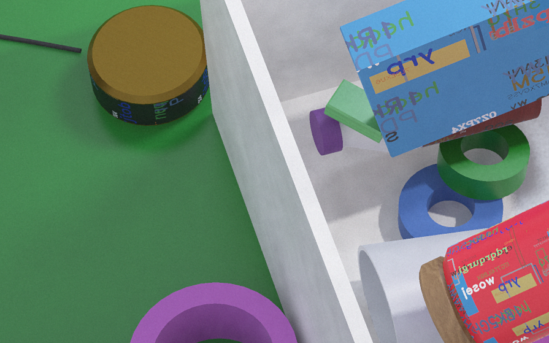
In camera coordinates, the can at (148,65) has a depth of 1250 mm.
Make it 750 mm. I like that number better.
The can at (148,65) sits 1250 mm from the camera.
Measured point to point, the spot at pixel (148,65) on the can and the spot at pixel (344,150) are 147 mm apart.
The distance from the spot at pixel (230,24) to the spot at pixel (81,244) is 238 mm.
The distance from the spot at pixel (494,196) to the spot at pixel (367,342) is 293 mm.
